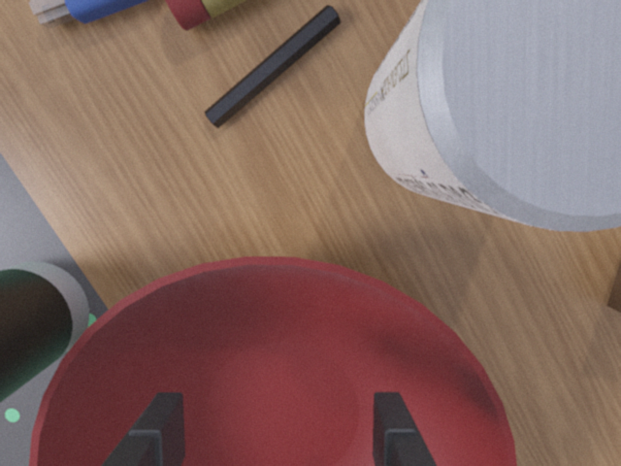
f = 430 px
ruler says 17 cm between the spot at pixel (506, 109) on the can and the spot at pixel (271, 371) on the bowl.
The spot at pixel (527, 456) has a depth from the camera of 22.7 cm.
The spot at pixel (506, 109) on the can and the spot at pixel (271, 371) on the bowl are 17 cm apart.
